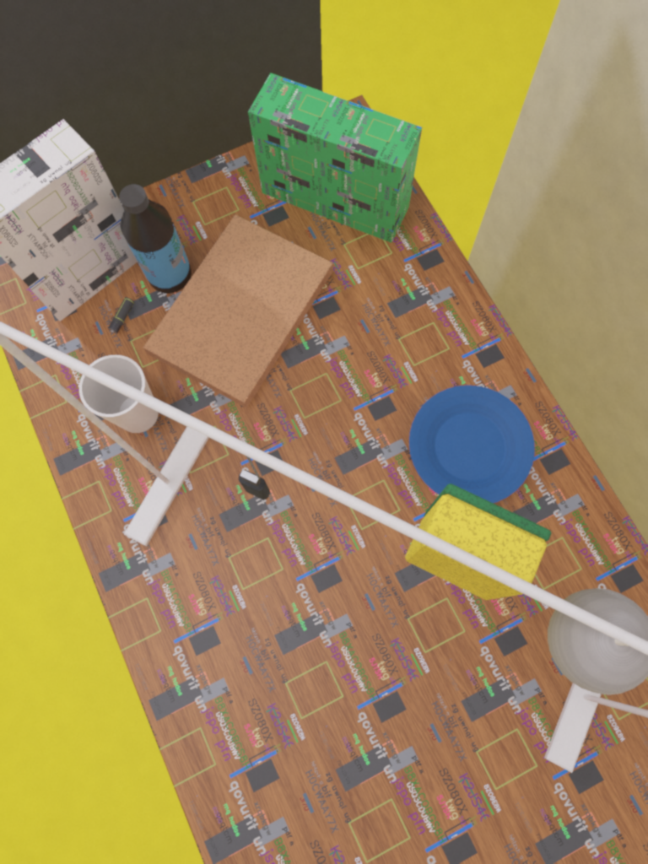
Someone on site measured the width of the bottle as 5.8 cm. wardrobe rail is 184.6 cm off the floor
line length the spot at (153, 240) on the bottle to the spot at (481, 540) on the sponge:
60.1 cm
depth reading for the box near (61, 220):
77.2 cm
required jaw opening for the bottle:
5.8 cm
